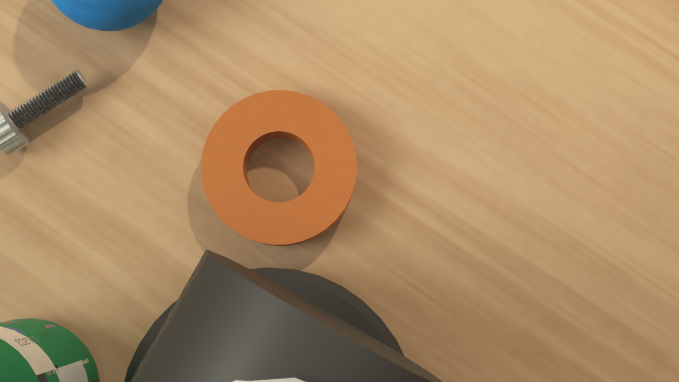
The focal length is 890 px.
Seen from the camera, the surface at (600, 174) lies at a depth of 413 mm.
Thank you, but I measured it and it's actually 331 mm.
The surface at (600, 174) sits 331 mm from the camera.
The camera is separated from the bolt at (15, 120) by 320 mm.
